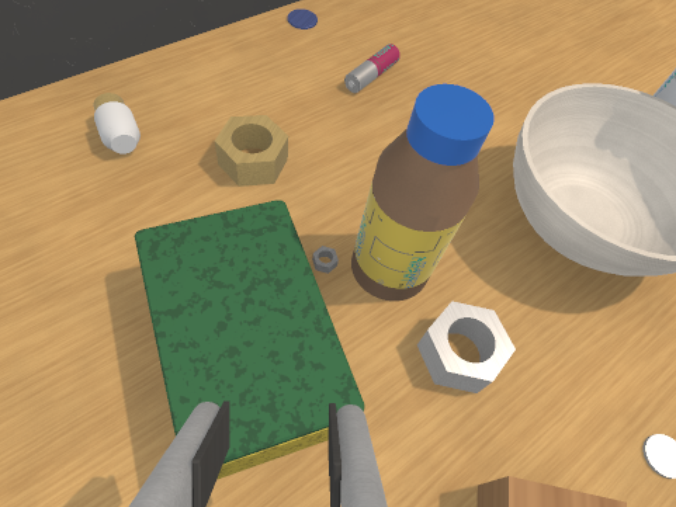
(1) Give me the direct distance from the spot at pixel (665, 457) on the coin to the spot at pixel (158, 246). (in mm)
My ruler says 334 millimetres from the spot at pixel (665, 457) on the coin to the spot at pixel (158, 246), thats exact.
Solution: 334
